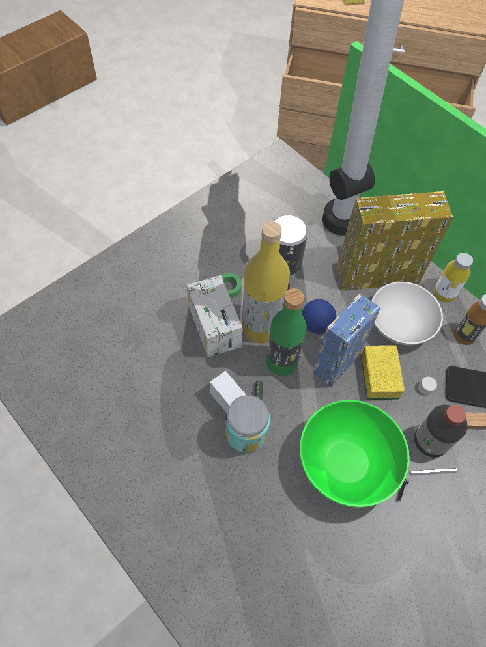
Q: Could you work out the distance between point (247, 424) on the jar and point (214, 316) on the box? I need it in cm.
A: About 21.9 centimetres.
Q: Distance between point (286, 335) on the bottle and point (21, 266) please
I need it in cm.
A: About 151.3 centimetres.
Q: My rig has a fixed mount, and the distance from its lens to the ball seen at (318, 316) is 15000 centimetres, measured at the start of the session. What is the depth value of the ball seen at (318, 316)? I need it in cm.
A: 15000 centimetres can't be right. It looks like about 111.5 centimetres.
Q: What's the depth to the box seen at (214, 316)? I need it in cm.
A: About 109.1 centimetres.
